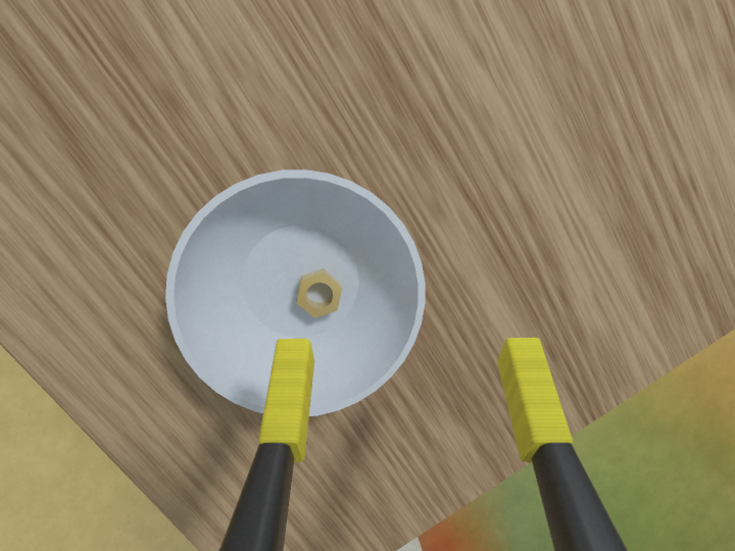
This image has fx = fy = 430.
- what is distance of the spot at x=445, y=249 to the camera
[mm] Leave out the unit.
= 217
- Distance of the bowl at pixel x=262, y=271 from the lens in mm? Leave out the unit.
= 202
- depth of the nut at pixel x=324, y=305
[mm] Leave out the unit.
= 203
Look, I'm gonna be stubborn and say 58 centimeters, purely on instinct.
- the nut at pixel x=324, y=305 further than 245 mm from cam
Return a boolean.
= False
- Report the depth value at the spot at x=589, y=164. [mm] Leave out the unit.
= 219
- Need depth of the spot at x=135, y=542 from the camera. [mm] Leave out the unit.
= 896
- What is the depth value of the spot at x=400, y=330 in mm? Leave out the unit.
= 192
